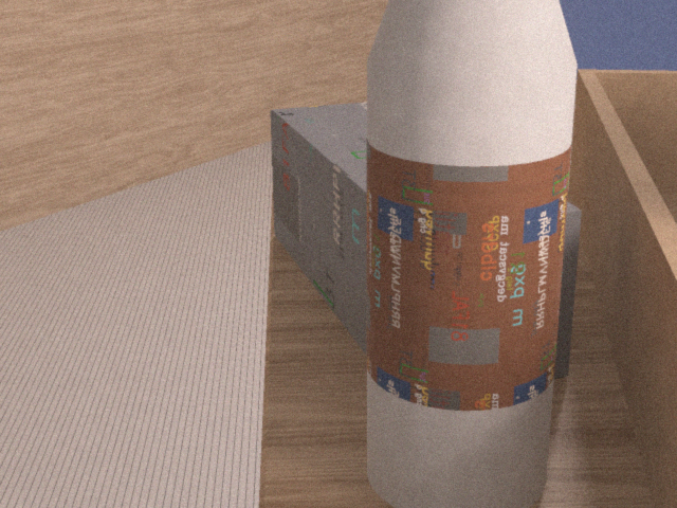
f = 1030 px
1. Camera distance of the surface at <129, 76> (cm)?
I'd say 332.3 cm.
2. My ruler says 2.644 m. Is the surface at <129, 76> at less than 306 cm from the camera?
yep
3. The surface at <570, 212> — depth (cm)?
It's 30.4 cm away.
